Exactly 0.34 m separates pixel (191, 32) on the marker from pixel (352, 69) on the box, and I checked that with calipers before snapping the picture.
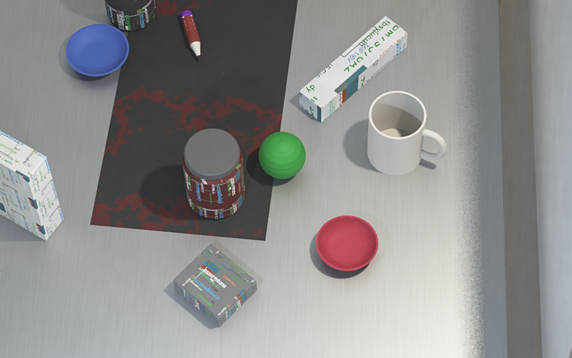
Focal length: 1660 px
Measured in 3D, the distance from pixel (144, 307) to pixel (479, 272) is 0.62 m.
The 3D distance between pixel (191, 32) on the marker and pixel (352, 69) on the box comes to 0.34 m.
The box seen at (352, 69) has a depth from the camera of 3.24 m.
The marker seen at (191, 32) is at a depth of 3.32 m.
